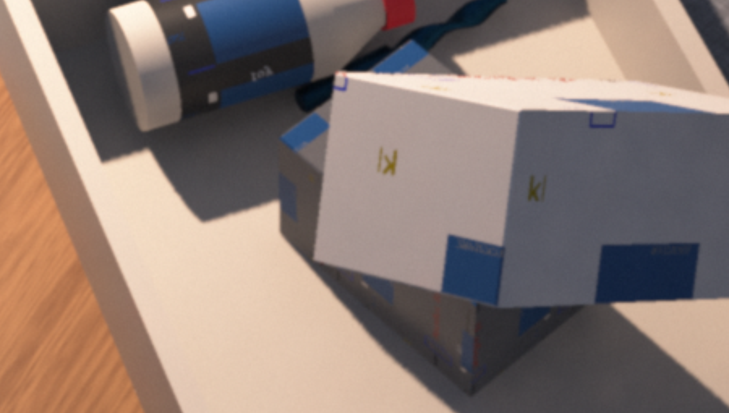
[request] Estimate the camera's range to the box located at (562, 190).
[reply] 129 centimetres.
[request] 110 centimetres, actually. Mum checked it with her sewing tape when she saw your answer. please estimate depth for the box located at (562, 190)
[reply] 110 centimetres.
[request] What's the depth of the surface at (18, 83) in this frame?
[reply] 131 centimetres.
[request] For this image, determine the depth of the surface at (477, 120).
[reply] 109 centimetres.
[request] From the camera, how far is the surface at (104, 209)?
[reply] 123 centimetres.
